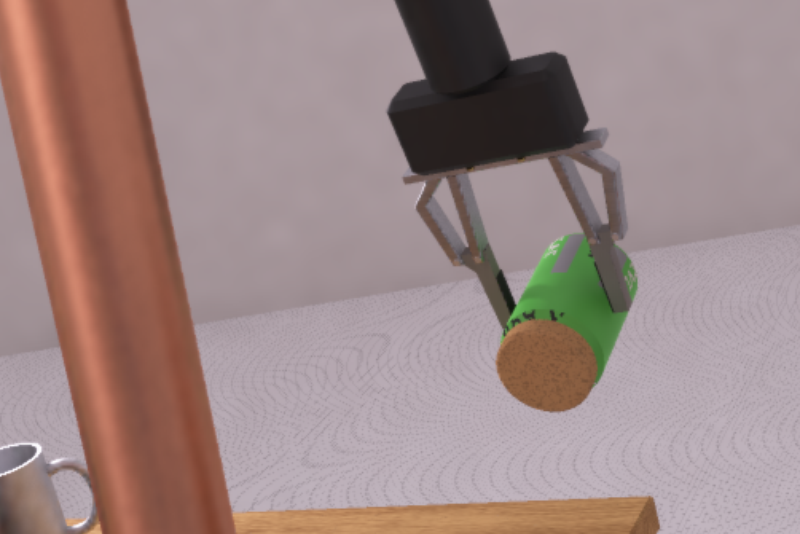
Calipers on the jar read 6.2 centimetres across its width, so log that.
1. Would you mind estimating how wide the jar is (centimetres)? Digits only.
6.2
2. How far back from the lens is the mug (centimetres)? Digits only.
128.7
